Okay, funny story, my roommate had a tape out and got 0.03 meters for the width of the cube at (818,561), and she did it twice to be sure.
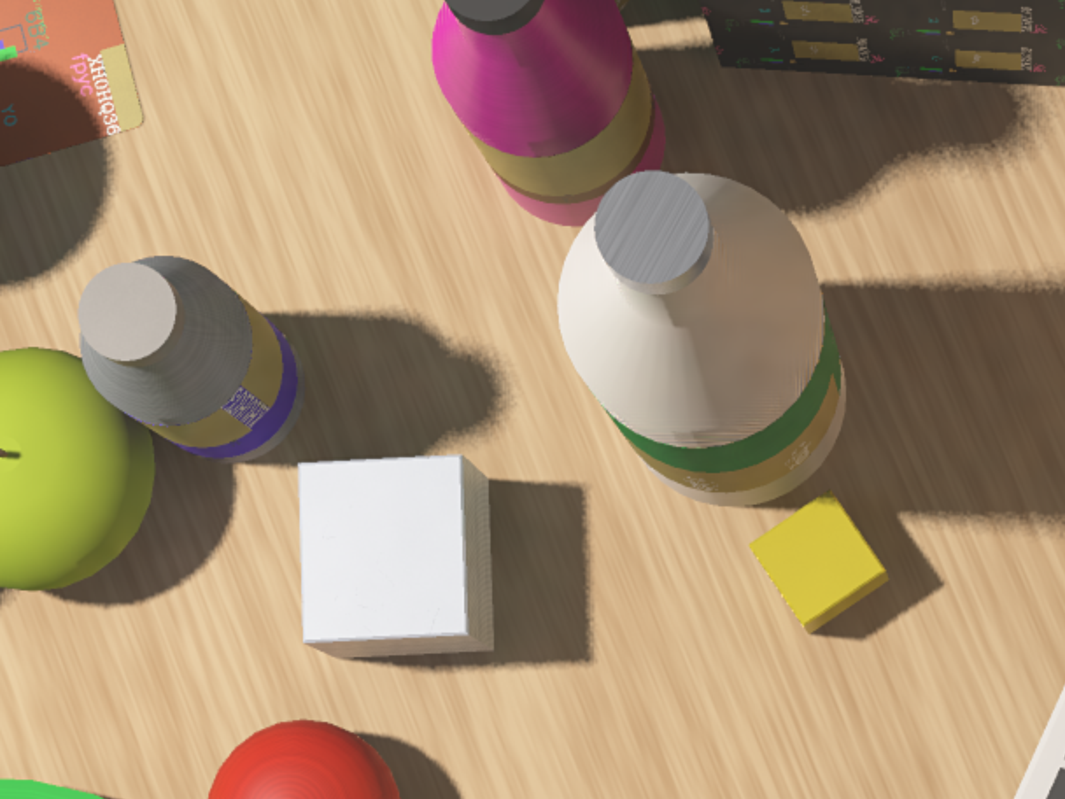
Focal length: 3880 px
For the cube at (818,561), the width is 0.03 meters.
